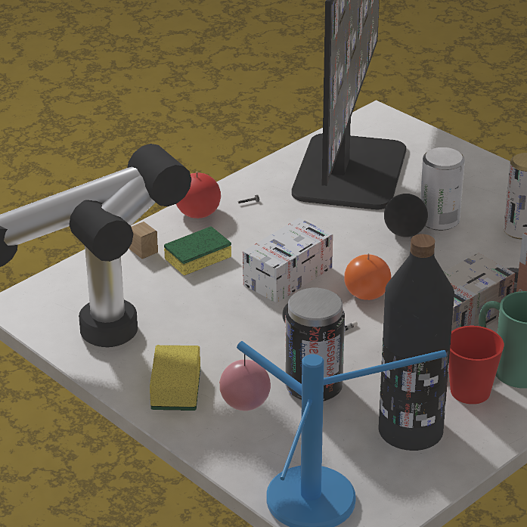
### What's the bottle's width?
about 0.09 metres

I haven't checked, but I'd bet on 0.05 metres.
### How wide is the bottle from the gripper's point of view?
about 0.09 metres

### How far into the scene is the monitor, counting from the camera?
about 2.7 metres

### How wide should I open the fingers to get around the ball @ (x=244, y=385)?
about 0.07 metres

